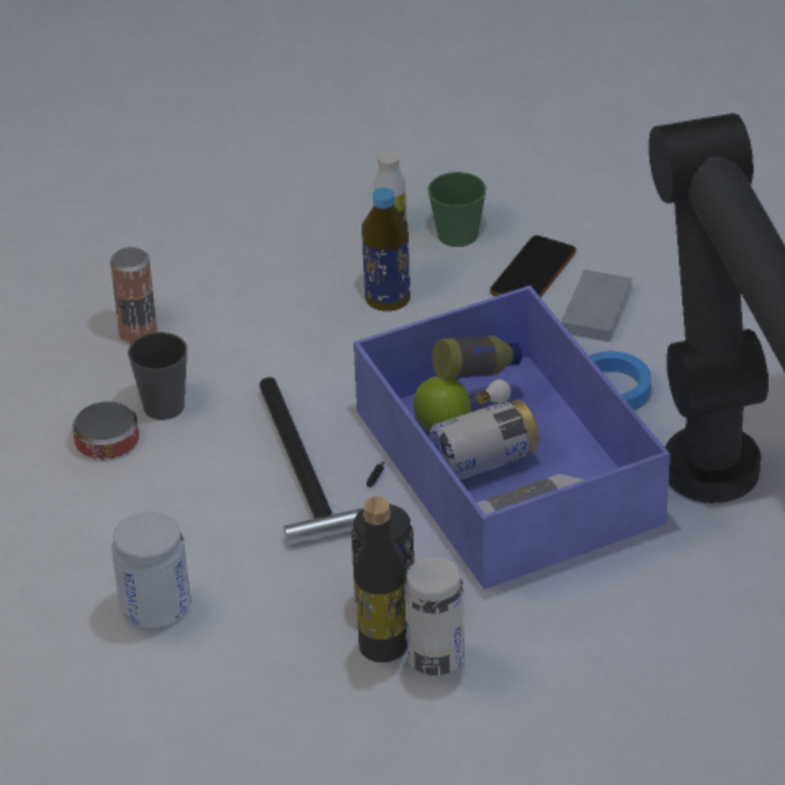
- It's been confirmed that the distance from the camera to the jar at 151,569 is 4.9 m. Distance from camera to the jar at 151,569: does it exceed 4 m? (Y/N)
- Y.
